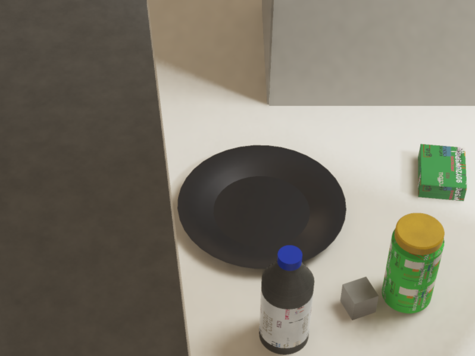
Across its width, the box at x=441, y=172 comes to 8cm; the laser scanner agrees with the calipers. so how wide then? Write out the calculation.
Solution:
True size ≈ 8.0 cm (given)
Answer: 8.0 cm
